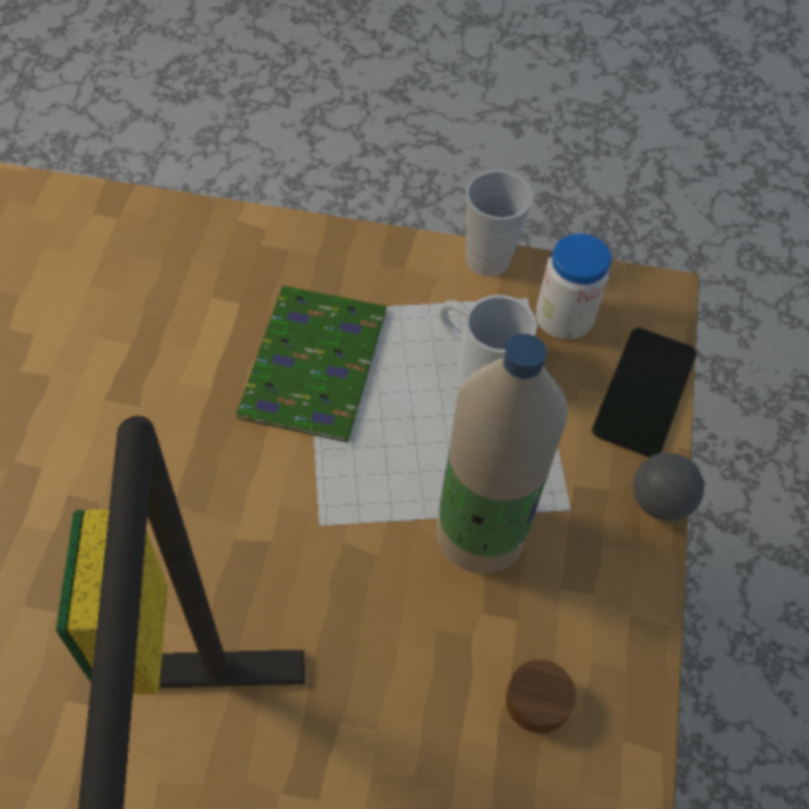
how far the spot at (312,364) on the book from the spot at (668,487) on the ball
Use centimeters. 38.6
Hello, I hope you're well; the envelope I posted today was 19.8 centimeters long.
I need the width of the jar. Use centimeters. 6.3
